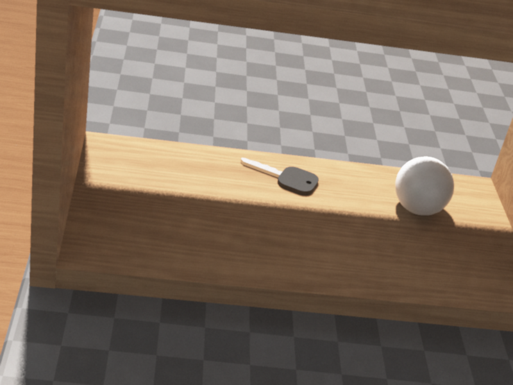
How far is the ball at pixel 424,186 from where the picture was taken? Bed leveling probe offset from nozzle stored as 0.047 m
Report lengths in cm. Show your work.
Physical span ≈ 4.0 cm
Endpoints: (395, 186), (453, 186)
Apparent span = 453 - 395 = 58 px
Focal length ≈ 940 px
Distance from the camera = focal length * physical span / apparent span = 940 * 4.0 / 58 = 64.8 cm
